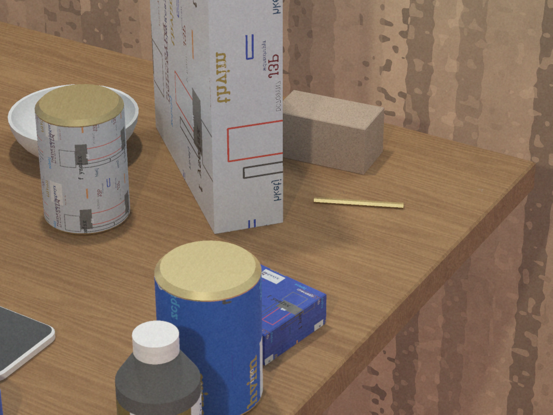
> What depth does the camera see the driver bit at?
~137cm
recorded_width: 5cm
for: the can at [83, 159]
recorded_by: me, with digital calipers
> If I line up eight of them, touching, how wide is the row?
40cm
